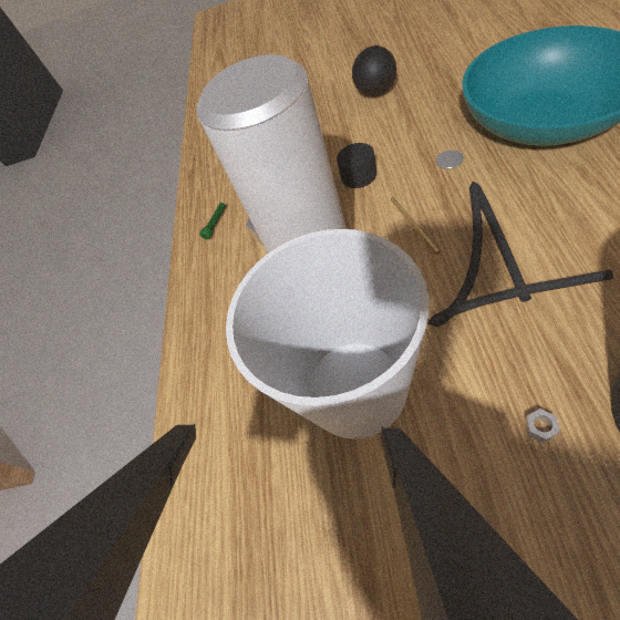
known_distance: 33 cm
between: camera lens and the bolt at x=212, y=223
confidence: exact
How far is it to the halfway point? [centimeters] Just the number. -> 16.5
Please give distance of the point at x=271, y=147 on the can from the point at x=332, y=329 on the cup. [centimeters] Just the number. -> 10.1
